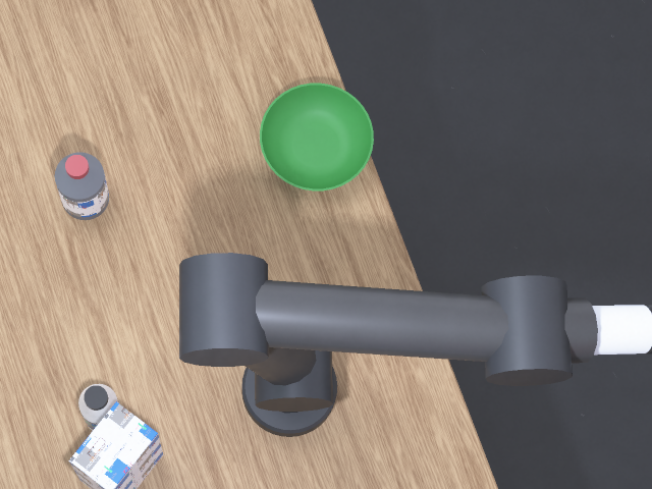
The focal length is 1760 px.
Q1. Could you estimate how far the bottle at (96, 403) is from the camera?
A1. 2.23 meters from the camera.

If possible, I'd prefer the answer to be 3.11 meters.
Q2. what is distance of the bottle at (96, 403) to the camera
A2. Maybe 2.23 meters.

